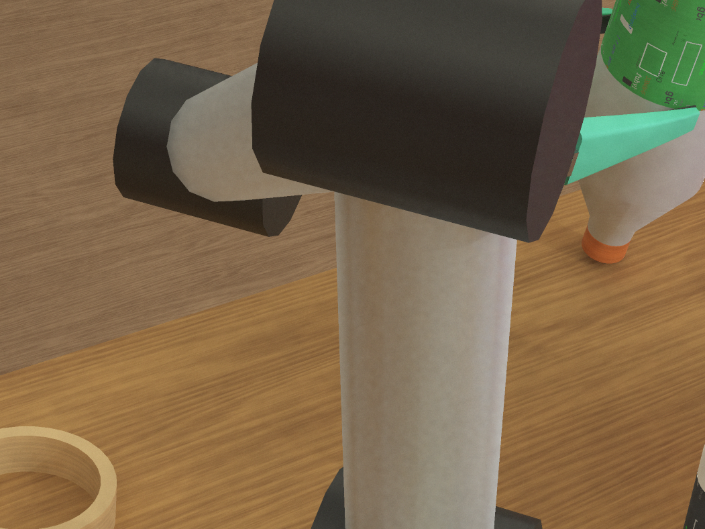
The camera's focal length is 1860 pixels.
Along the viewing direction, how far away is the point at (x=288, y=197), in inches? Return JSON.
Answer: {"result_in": 39.5}
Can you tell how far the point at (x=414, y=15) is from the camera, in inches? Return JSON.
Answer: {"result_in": 20.9}
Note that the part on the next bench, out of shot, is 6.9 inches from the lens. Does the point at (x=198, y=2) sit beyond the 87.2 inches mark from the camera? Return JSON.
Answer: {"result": true}
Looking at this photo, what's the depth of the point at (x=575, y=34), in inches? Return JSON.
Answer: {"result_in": 21}
